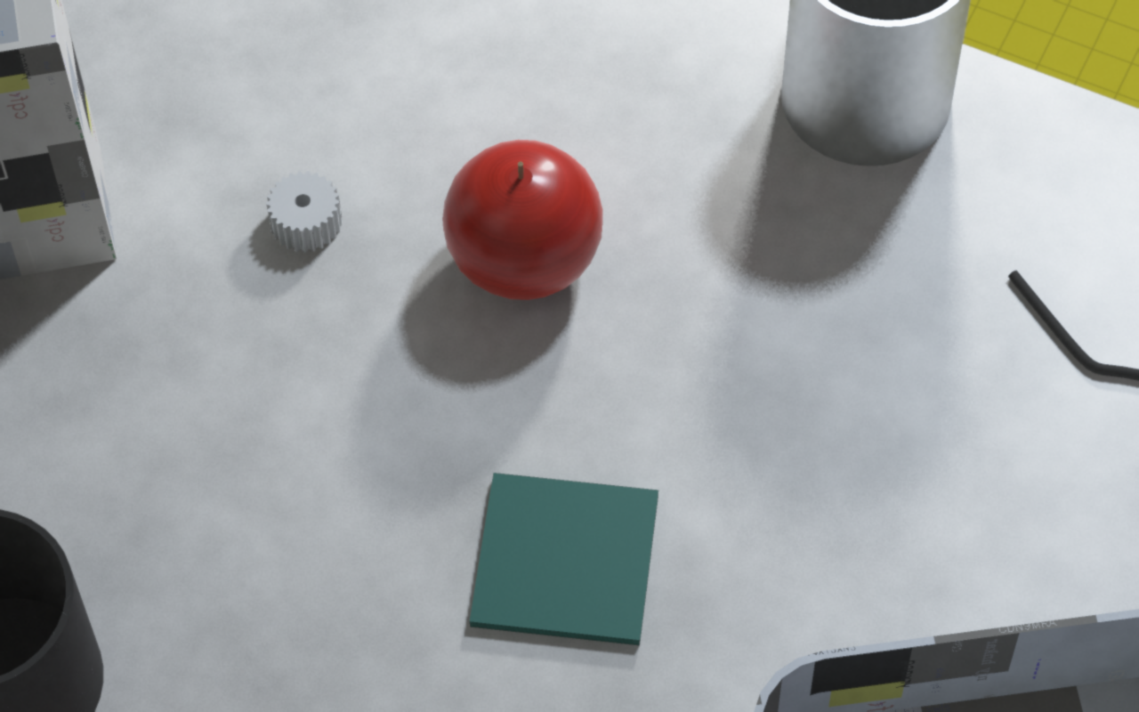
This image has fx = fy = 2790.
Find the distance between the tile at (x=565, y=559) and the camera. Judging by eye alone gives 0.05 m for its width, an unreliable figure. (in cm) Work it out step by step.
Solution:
Real size ≈ 7.5 cm
Edges: (481, 549), (649, 567)
Apparent size = sqrt((649 - 481)^2 + (567 - 549)^2) = 169 px
Depth = focal length * real size / apparent size = 2790 * 7.5 / 169 = 123.8 cm
